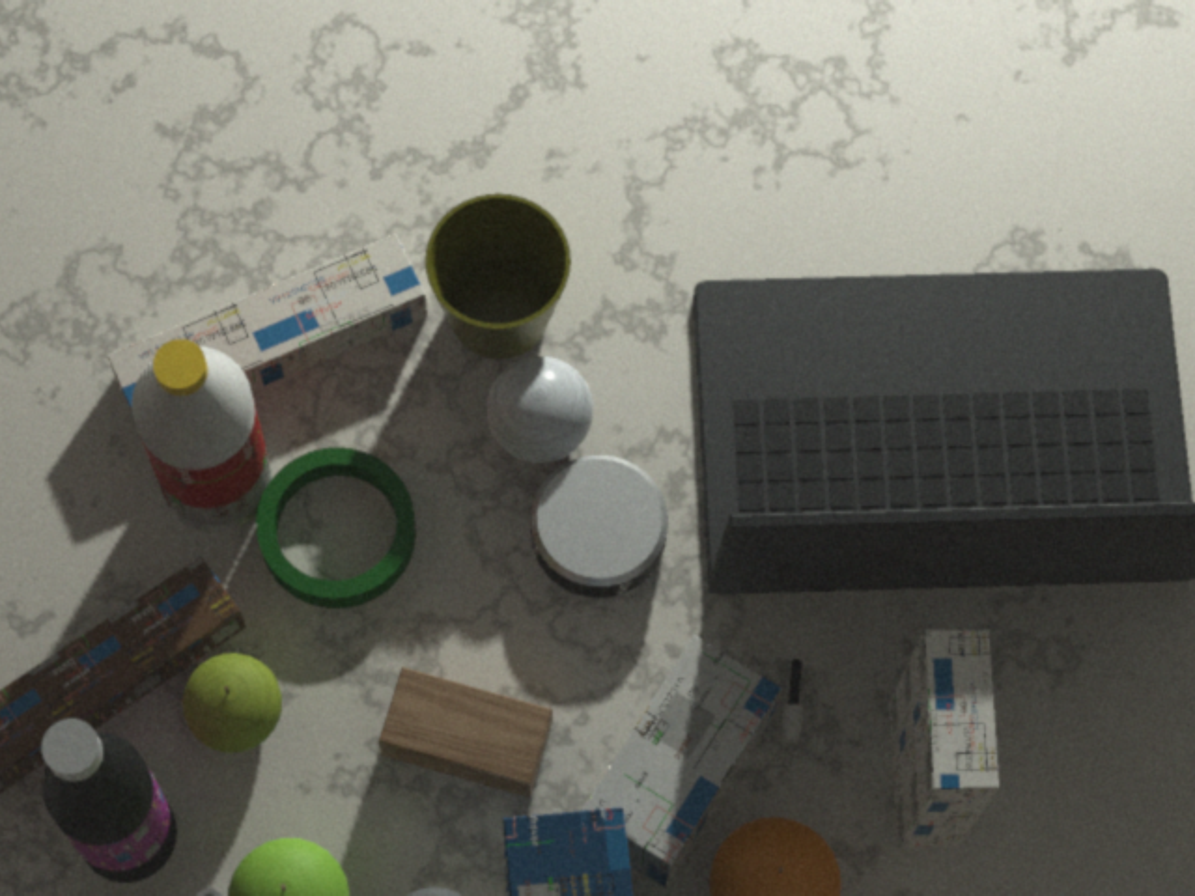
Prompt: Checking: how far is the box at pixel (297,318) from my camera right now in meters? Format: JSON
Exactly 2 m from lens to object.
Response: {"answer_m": 2}

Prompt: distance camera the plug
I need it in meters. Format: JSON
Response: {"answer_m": 1.94}

